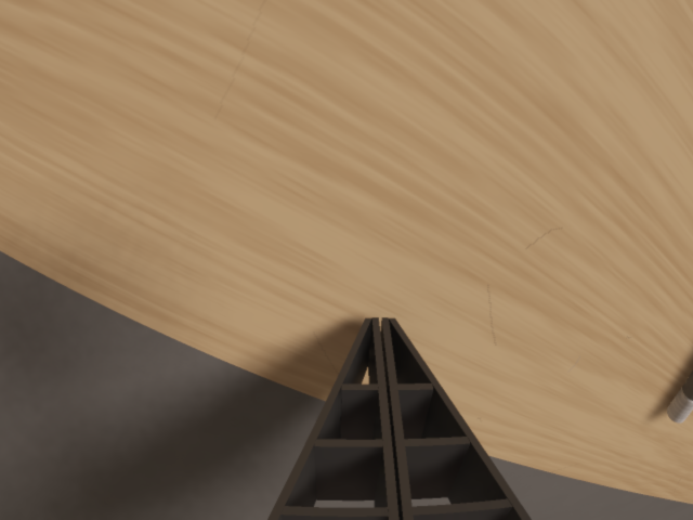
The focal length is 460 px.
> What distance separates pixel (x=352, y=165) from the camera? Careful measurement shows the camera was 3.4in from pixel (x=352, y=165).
3.4in
